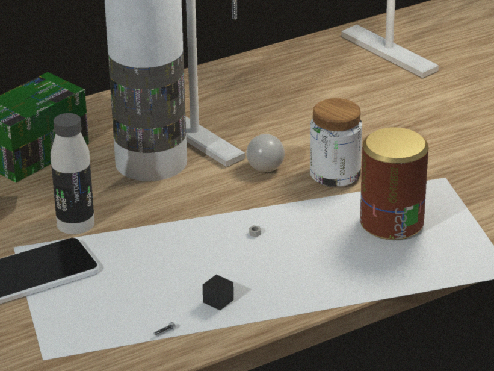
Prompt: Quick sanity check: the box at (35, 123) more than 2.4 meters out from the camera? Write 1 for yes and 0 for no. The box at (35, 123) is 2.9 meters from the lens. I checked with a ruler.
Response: 1

